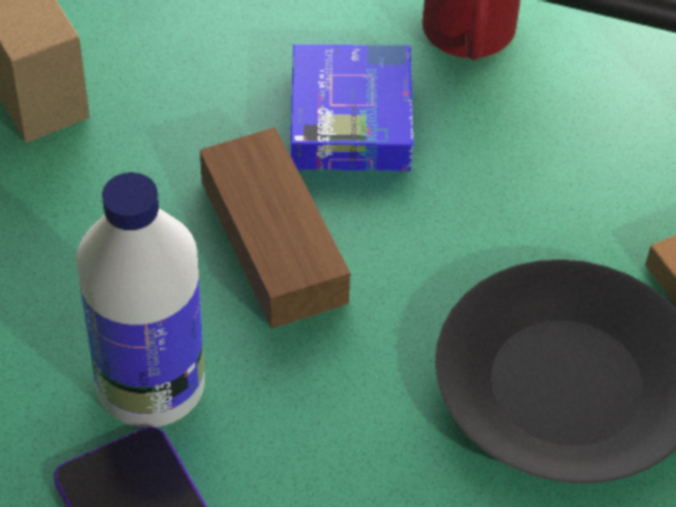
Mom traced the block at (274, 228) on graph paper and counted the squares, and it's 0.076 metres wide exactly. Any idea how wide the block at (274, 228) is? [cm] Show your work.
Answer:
Actual size = 7.6 cm (given)
No estimate is needed, so the answer is 7.6 cm.
